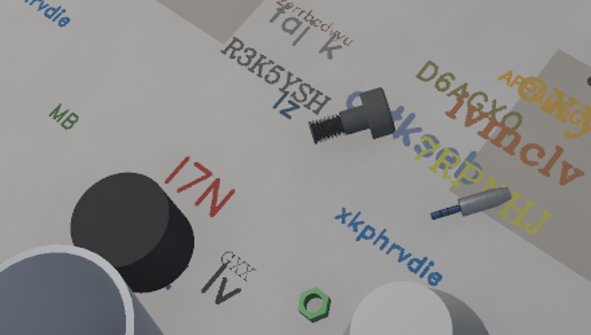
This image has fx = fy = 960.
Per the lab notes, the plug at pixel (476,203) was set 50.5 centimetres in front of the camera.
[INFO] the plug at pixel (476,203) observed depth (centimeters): 50.5
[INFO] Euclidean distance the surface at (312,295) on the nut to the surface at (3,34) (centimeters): 27.6
